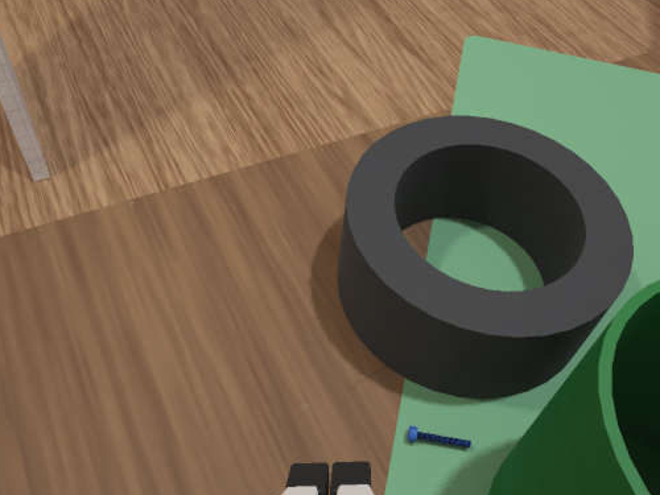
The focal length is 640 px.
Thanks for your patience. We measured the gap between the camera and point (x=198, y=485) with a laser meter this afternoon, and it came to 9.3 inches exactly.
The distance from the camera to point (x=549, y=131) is 14.7 inches.
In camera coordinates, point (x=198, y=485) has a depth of 9.3 inches.
